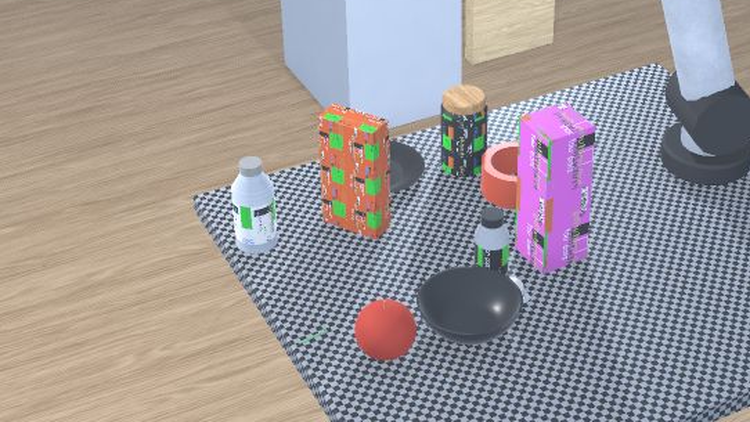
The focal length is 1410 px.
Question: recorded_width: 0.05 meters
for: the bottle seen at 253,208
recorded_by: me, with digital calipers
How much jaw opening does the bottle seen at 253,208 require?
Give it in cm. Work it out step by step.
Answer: Real size ~ 5.0 cm (as stated)
No estimate is needed, so the answer is 5.0 cm.
